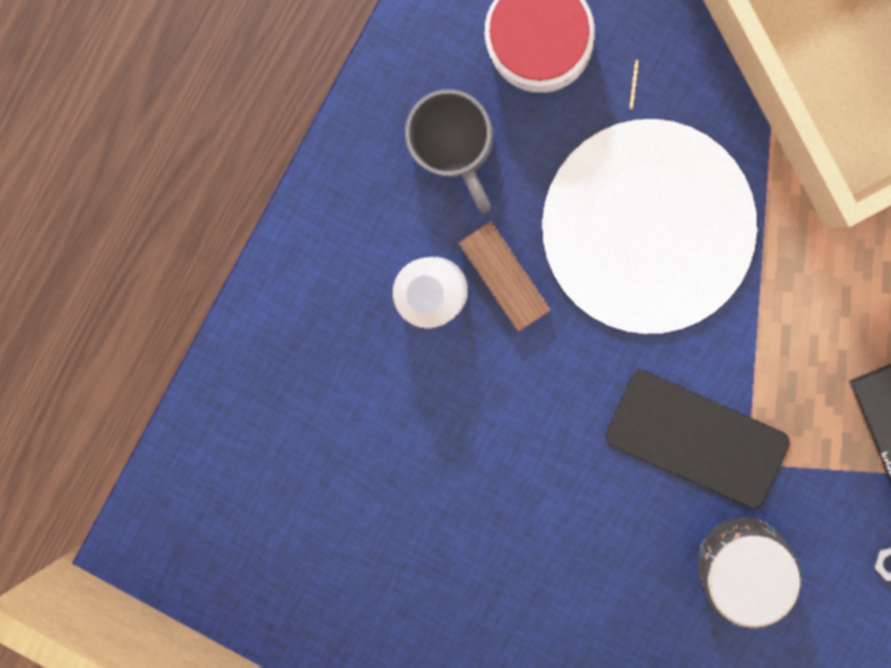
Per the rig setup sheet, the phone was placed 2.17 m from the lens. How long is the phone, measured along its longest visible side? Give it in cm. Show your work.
Distance ≈ 217.0 cm (from the question)
Edge pixels: (618, 404), (777, 474)
Size in pixels = √((777 − 618)² + (474 − 404)²) = 174 px
Focal length ≈ 3110 px
True size = distance × size in pixels ÷ focal length = 217.0 × 174 ÷ 3110 = 12.1 cm
